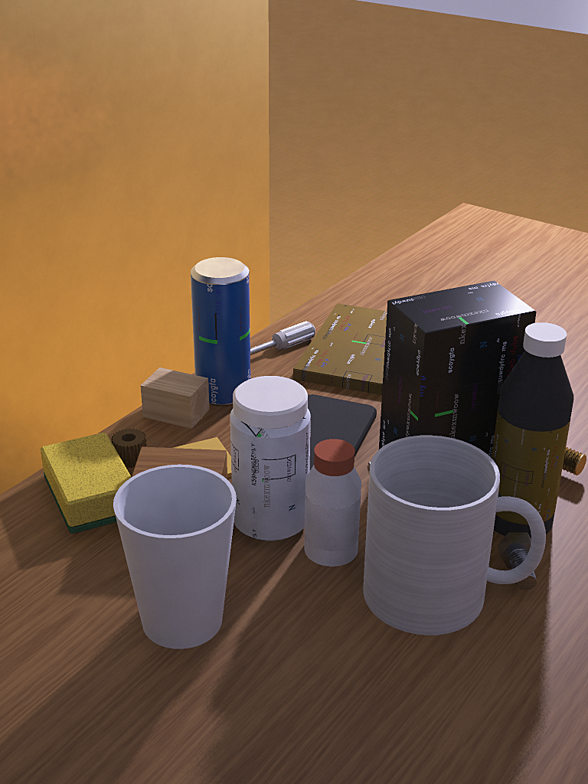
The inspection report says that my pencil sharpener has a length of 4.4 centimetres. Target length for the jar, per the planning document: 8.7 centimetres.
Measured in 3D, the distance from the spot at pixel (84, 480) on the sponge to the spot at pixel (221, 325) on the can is 19.9 centimetres.
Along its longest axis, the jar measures 12.9 centimetres.
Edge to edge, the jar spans 6 centimetres.
